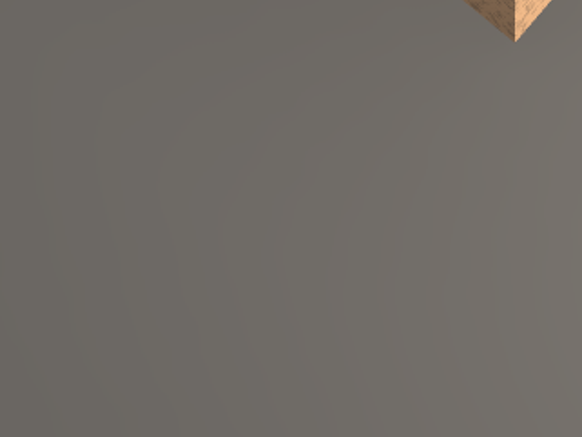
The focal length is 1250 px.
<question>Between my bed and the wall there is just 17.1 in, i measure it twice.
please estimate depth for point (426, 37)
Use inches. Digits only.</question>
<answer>5.7</answer>
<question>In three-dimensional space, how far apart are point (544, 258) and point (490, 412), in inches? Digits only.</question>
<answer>0.7</answer>
